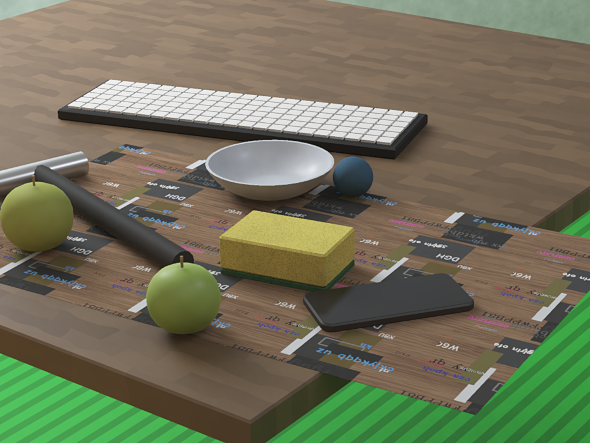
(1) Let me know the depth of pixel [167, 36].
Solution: About 208.9 centimetres
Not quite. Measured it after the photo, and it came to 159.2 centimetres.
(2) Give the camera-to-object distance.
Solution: 159.2 centimetres
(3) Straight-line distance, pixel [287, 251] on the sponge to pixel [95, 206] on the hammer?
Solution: About 18.5 centimetres
